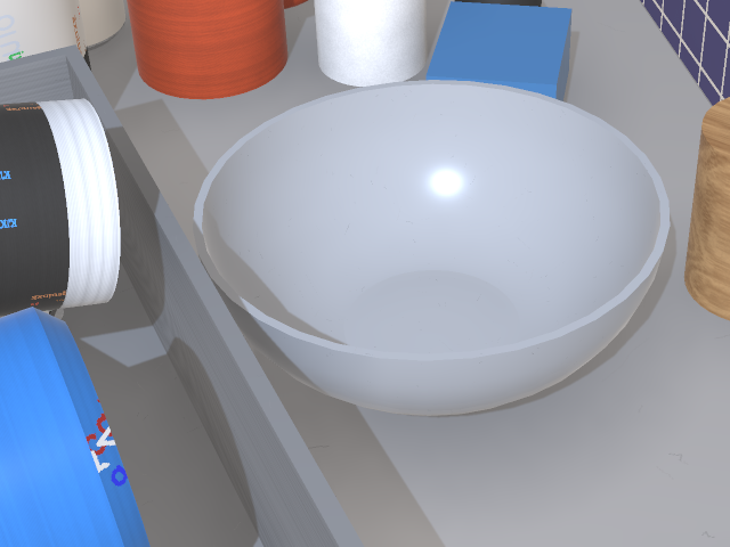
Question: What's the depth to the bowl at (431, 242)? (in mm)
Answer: 553 millimetres

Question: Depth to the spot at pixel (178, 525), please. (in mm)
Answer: 452 millimetres

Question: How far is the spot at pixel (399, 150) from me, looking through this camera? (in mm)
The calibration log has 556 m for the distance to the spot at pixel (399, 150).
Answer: It looks closer to 556 millimetres, so I'd double-check that 556 m.

